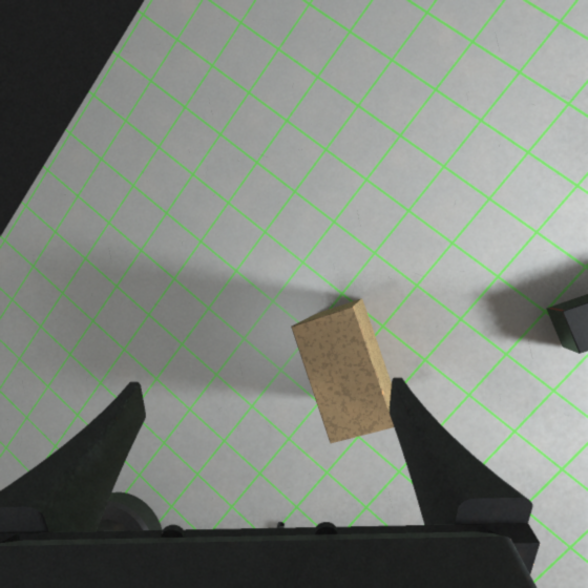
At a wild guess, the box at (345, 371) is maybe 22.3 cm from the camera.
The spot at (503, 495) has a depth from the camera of 9.7 cm.
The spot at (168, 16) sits 38.4 cm from the camera.
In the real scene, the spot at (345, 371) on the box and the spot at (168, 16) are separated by 36.4 cm, point to point.
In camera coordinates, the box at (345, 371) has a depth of 26 cm.
